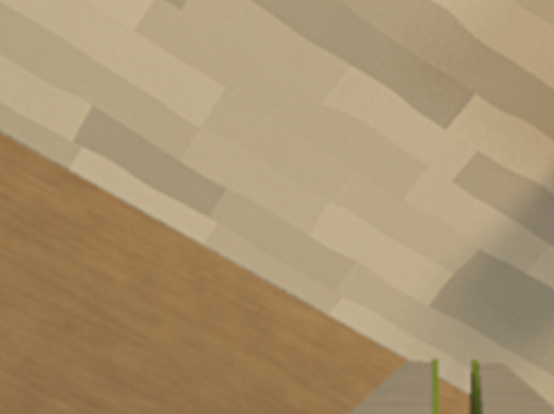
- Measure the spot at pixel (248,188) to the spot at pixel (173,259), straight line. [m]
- approx. 1.1 metres
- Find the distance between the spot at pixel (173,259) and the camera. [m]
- approx. 1.315 metres
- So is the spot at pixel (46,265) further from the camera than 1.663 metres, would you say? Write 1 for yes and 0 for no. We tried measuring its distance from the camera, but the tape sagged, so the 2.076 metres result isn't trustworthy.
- 0
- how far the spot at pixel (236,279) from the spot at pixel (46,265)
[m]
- approx. 0.292 metres
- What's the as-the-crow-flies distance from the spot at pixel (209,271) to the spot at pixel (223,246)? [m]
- approx. 1.084 metres
